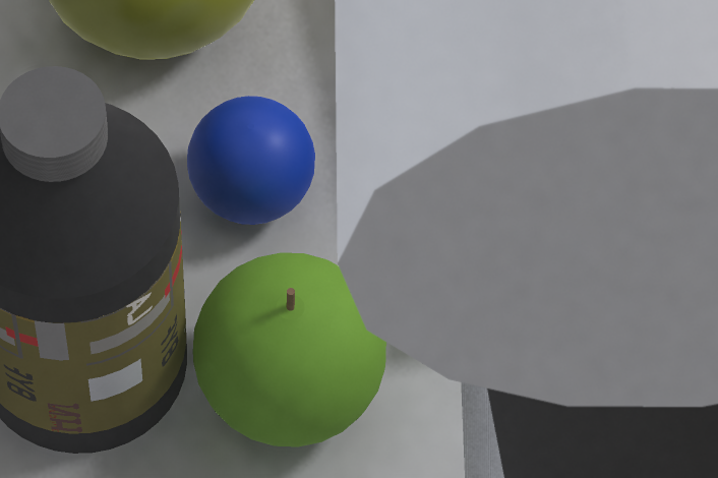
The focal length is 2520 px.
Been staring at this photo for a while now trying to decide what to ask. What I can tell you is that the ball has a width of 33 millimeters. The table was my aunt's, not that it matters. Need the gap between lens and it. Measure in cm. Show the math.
Physical size = 3.3 cm (your figure)
Endpoints: (187, 160), (314, 160)
Apparent size = 314 - 187 = 127 px
Distance = focal length · physical size / apparent size = 2520 · 3.3 / 127 = 65.5 cm
